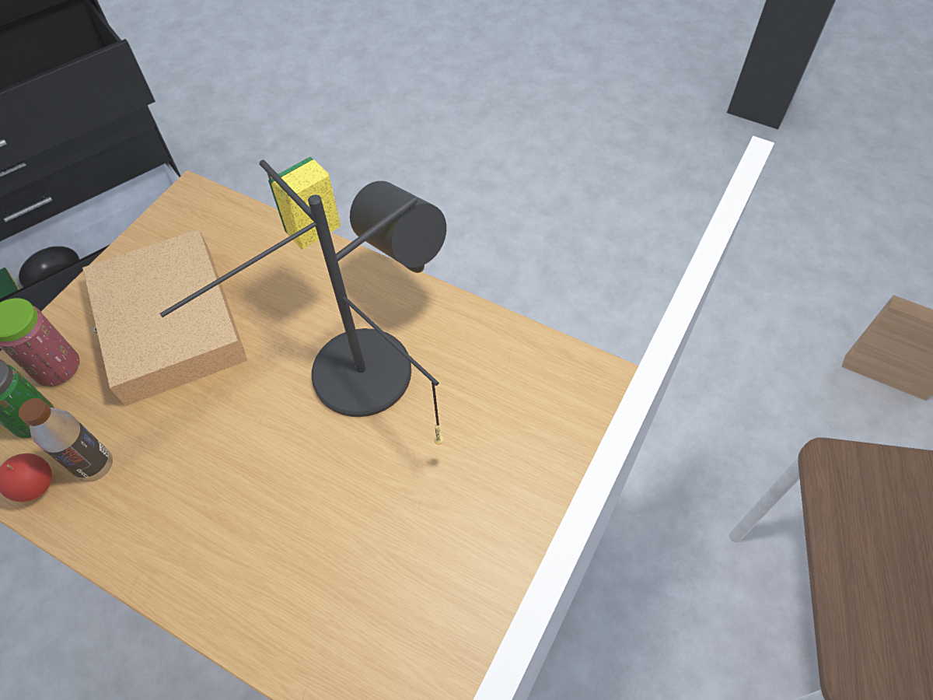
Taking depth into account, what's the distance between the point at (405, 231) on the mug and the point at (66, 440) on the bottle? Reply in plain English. Just about 48.1 cm.
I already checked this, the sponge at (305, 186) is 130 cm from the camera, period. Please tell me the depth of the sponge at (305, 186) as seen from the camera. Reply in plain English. 130 cm, going by the figure you gave.
